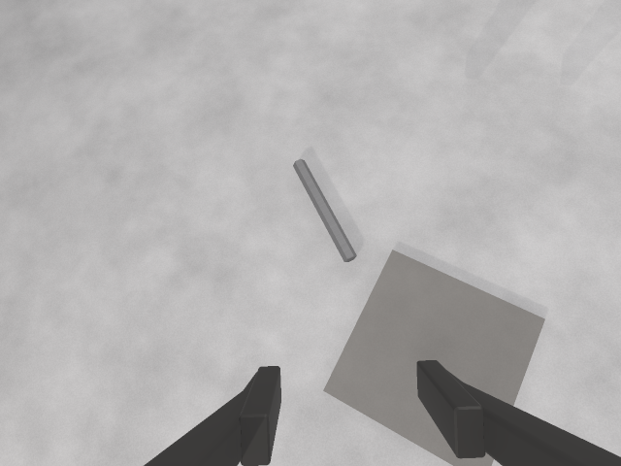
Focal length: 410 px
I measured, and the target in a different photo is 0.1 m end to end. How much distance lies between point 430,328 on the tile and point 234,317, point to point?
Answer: 0.115 m
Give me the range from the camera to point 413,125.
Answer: 0.281 m
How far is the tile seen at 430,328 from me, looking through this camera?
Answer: 0.232 m
